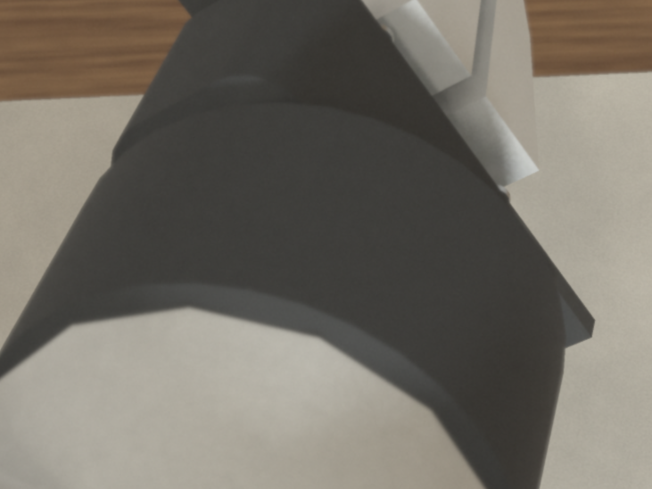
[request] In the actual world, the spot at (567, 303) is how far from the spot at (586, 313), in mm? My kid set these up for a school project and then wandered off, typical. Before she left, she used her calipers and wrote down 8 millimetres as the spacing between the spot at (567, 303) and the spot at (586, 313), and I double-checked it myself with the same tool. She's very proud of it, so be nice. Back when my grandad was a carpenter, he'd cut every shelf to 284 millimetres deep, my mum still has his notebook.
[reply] 8 millimetres
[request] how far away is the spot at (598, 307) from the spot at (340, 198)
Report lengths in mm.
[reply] ~341 millimetres
